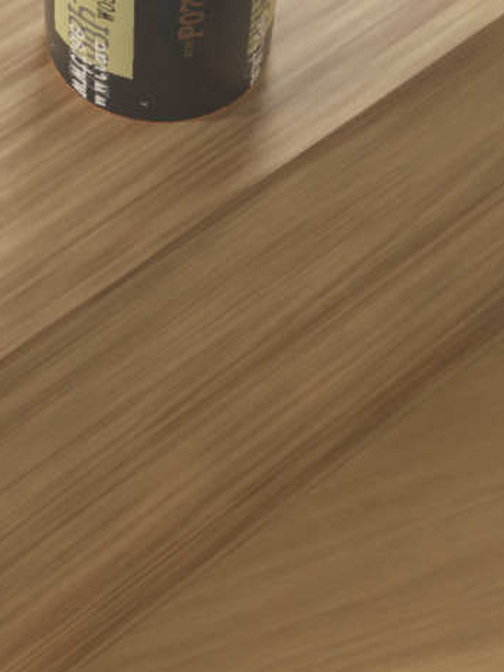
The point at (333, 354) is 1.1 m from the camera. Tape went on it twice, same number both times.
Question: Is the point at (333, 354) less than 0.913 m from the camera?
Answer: no

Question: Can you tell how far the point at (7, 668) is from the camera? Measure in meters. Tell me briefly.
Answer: Depth: 1.093 m.

